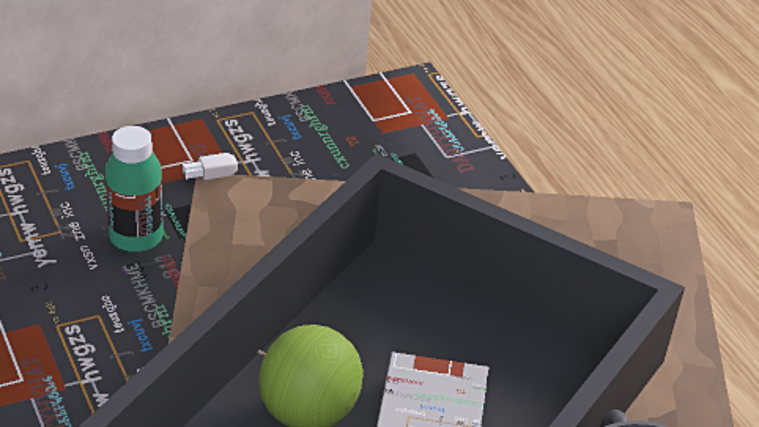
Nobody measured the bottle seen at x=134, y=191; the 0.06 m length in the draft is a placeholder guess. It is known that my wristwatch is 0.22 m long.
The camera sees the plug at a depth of 1.33 m.
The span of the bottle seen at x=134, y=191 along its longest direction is 0.1 m.
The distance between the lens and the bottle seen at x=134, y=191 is 1.23 m.
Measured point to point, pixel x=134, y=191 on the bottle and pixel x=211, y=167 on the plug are 0.12 m apart.
